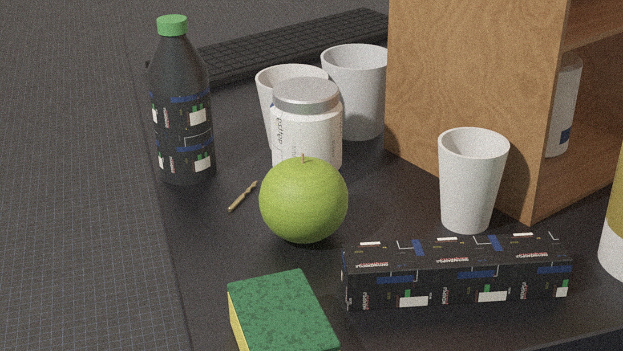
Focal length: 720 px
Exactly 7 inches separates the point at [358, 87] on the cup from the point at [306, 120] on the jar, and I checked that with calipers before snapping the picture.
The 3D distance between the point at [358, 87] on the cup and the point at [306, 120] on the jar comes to 7 inches.
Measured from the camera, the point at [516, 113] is 34.9 inches away.
